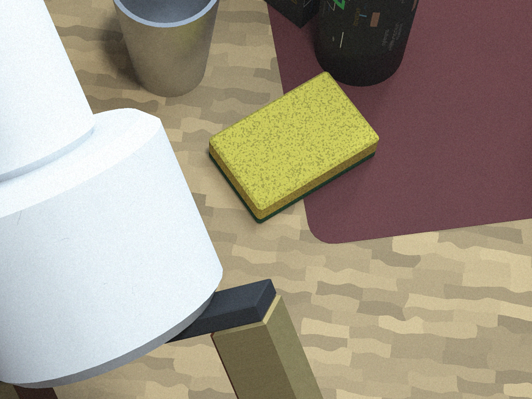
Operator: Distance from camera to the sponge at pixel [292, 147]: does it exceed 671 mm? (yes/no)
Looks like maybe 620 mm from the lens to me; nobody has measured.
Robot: yes
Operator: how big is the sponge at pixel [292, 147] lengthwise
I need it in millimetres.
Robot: approximately 94 mm
